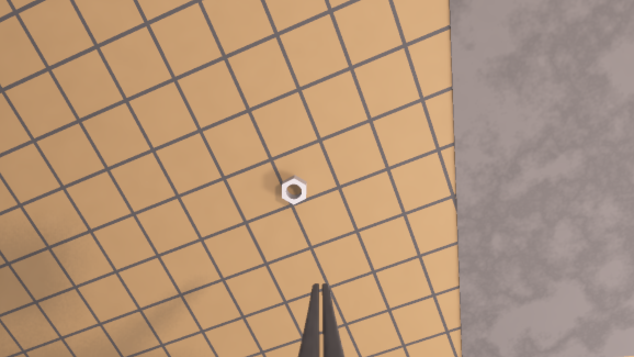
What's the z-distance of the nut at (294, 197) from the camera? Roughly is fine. roughly 0.21 m
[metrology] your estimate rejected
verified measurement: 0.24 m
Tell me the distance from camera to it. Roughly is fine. 0.24 m
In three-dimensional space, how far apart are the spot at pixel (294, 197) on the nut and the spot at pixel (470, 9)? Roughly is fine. roughly 0.14 m
